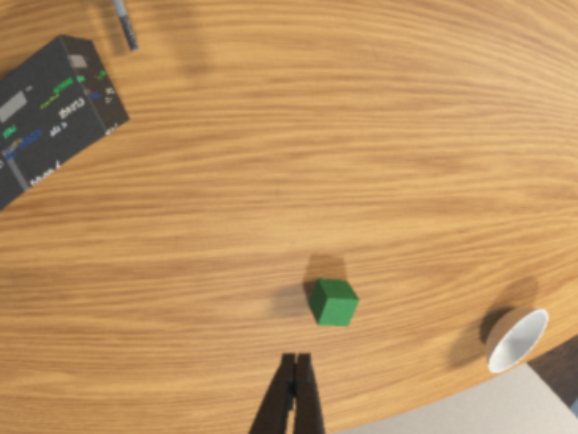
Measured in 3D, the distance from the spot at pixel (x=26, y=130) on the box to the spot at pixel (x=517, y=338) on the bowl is 0.55 m.
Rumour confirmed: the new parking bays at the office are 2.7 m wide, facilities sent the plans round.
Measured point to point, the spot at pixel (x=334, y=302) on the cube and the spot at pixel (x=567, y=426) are 0.84 m apart.
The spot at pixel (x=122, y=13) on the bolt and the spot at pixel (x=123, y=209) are 0.122 m apart.
